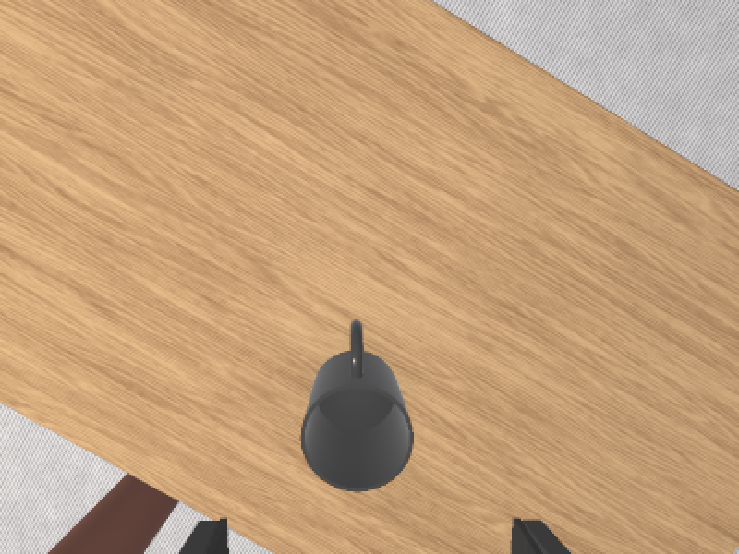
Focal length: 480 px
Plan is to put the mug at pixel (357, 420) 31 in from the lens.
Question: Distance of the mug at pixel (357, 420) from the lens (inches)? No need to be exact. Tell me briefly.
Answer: Around 17 in.

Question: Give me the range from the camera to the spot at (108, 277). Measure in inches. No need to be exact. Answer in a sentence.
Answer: I'd say 17 in.

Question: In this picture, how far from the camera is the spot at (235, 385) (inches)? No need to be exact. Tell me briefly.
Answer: About 17 in from the camera.

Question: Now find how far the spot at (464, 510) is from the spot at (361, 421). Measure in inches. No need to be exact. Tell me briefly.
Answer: approx 5 in

